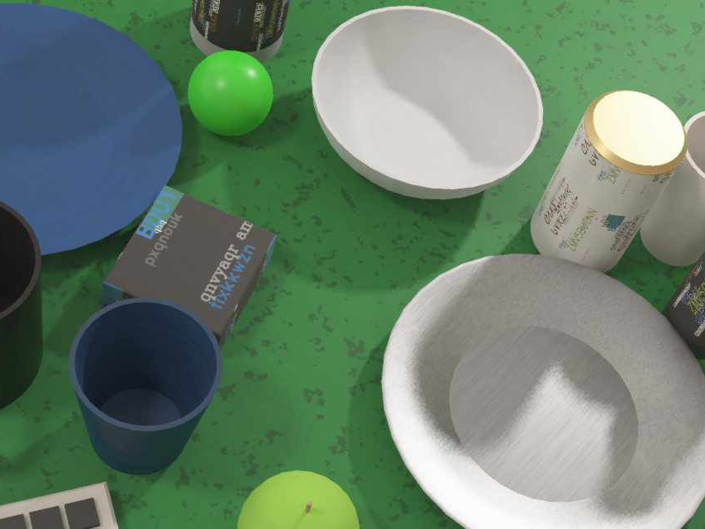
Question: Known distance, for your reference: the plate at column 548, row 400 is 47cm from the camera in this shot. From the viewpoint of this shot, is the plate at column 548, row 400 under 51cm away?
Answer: Yes.

